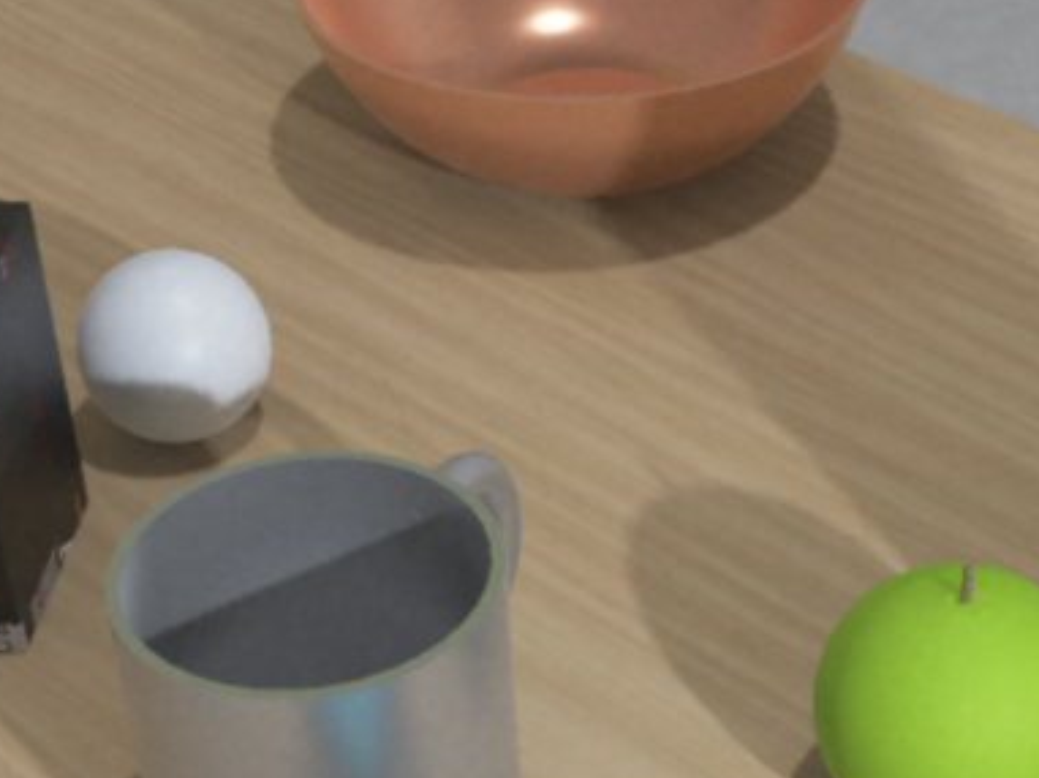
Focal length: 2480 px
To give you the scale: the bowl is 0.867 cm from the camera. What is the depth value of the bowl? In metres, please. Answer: That 0.867 cm doesn't fit this picture. I'd estimate 0.867 metres.
